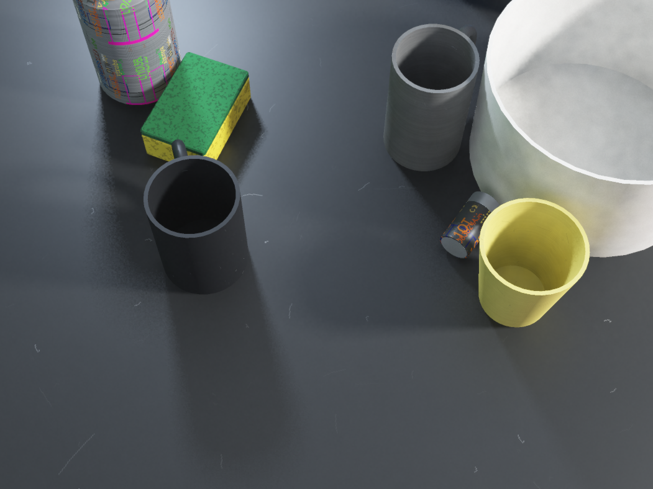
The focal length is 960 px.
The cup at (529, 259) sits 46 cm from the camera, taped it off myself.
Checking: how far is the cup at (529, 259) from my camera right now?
46 cm
